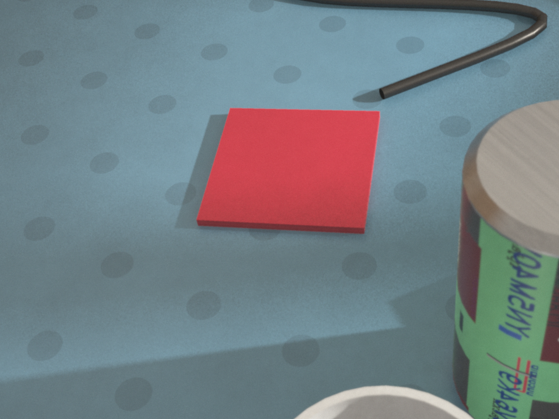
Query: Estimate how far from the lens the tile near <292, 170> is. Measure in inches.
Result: The tile near <292, 170> sits 17.3 in from the camera.
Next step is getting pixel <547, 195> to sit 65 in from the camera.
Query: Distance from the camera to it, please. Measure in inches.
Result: Along the camera's viewing axis, pixel <547, 195> is 10 in out.
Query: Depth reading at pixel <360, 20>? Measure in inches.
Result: The depth of pixel <360, 20> is 20.6 in.
